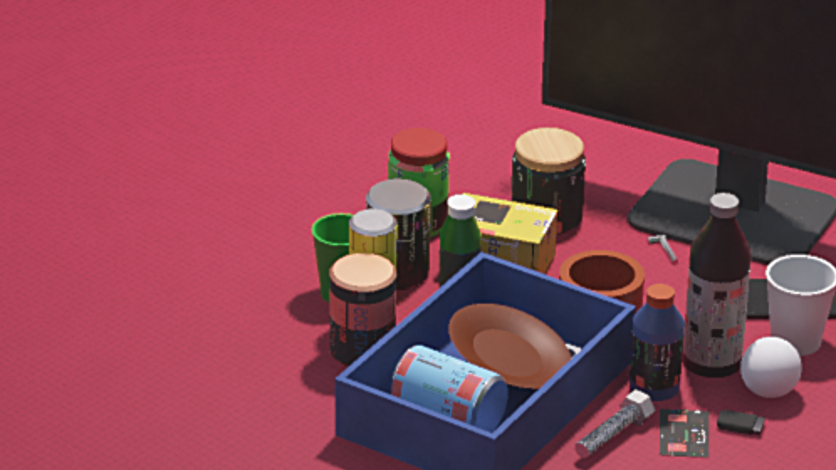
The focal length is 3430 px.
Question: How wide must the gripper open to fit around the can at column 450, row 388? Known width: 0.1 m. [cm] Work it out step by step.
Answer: Physical size: about 10.0 cm (as stated)
So the width is 10.0 cm.
